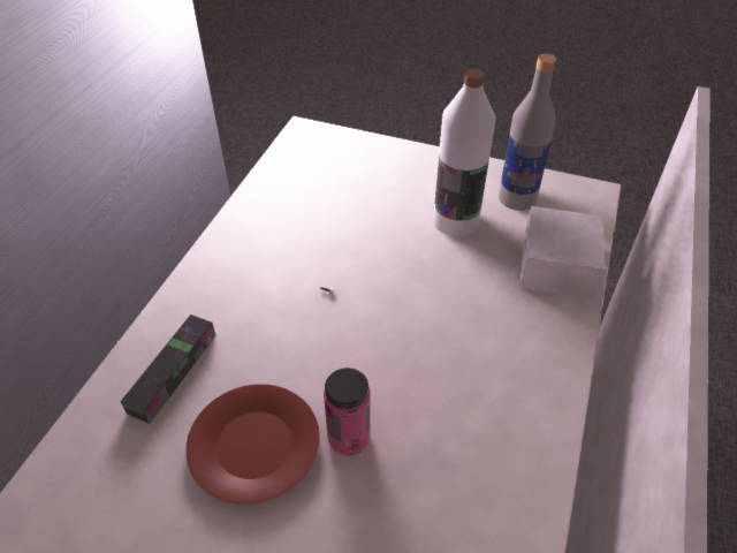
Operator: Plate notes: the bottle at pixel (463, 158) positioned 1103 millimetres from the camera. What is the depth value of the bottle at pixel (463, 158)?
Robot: 1103 millimetres
